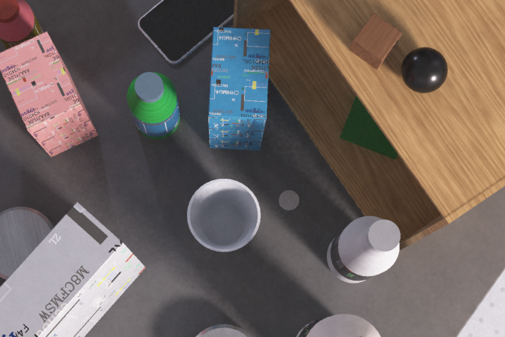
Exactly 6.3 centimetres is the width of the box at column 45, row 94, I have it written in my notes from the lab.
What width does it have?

6.3 centimetres.

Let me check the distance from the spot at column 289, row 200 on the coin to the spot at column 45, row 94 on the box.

Around 31.4 centimetres.

